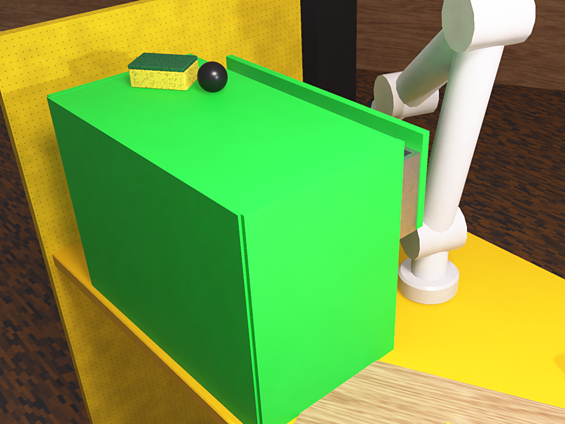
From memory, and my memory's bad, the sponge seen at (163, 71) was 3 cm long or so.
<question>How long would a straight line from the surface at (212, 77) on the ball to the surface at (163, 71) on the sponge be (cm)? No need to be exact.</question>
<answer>approx. 8 cm</answer>
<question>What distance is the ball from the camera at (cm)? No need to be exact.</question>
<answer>approx. 97 cm</answer>
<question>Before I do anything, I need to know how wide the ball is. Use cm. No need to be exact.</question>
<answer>approx. 4 cm</answer>
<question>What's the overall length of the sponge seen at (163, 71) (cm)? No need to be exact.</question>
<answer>approx. 10 cm</answer>
